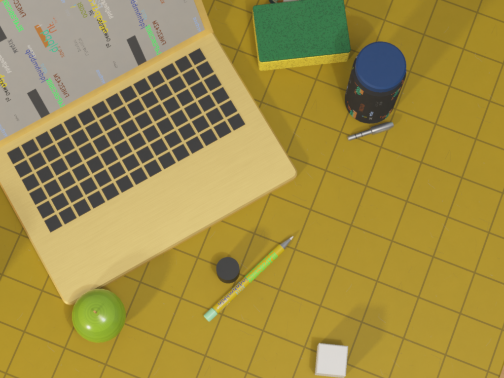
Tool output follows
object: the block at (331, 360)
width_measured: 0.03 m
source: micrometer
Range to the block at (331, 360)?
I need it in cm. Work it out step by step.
Real size ≈ 3.0 cm (your figure)
Edge pixels: (316, 359), (346, 362)
Size in pixels = √((346 − 316)² + (362 − 359)²) = 30 px
Focal length ≈ 1150 px
Distance from the camera = focal length × real size ÷ size in pixels = 1150 × 3.0 ÷ 30 = 115.0 cm
